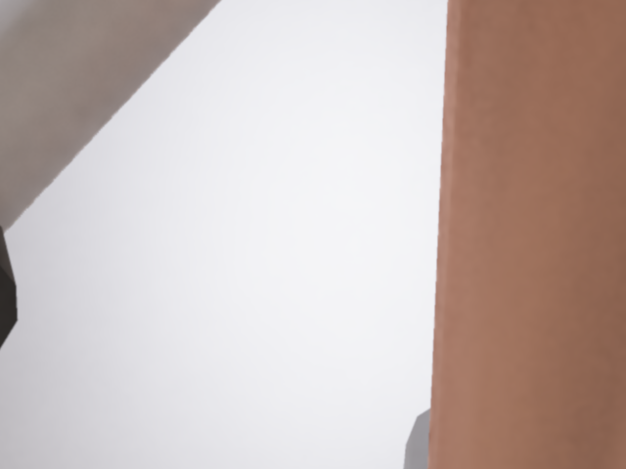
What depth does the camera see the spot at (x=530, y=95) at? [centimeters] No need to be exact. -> 23
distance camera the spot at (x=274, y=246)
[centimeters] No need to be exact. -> 78
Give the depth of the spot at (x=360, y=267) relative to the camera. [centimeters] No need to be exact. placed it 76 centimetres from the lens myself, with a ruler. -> 76
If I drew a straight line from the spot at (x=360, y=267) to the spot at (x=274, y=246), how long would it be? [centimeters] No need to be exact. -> 6
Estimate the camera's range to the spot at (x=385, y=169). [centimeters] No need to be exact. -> 82
